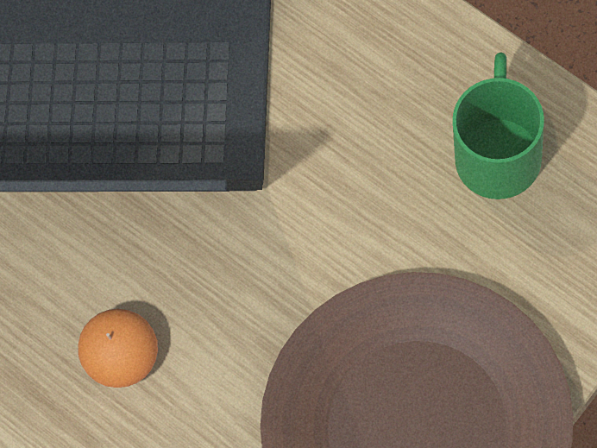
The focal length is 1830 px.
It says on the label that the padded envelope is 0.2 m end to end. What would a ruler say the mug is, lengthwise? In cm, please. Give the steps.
Depth ≈ 151.0 cm
Edge pixels: (494, 58), (502, 199)
Apparent size = √((502 − 494)² + (199 − 58)²) = 141 px
True size = depth × apparent size ÷ focal length = 151.0 × 141 ÷ 1830 = 11.6 cm
